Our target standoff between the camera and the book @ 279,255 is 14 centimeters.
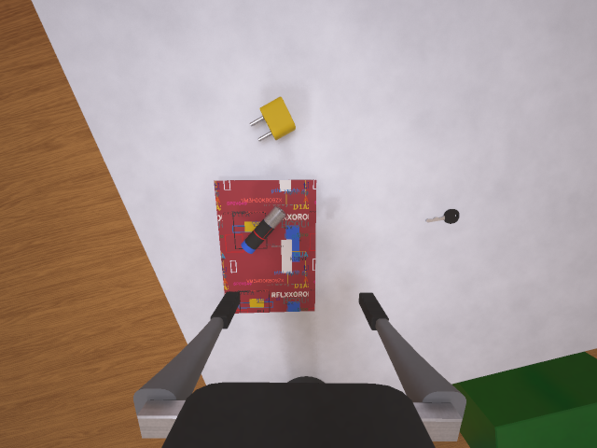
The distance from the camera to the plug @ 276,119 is 23.8 centimeters.
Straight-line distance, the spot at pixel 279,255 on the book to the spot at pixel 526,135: 36.1 centimeters.
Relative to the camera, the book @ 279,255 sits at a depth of 27.3 centimeters.
